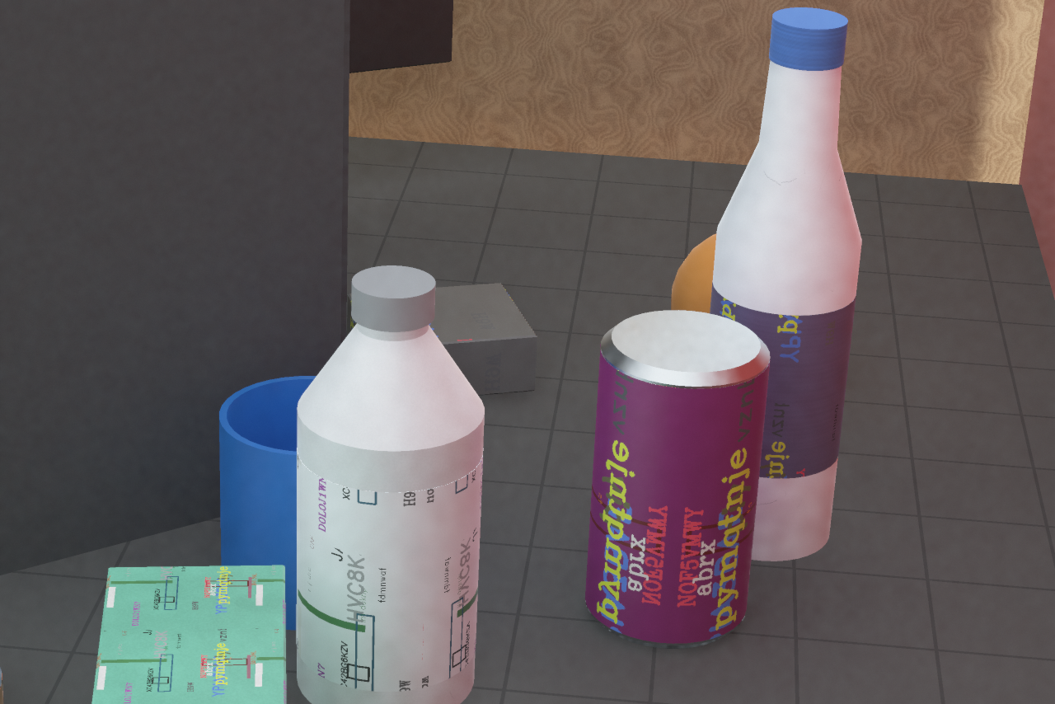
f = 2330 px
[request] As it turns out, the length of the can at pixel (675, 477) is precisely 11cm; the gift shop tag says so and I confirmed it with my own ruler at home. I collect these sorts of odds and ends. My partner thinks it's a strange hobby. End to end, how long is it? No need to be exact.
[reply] 11cm
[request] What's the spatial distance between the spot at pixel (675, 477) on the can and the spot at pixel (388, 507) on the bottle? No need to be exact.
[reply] About 10cm
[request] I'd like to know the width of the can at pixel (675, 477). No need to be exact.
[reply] About 5cm
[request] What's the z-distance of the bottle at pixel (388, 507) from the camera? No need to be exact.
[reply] About 68cm
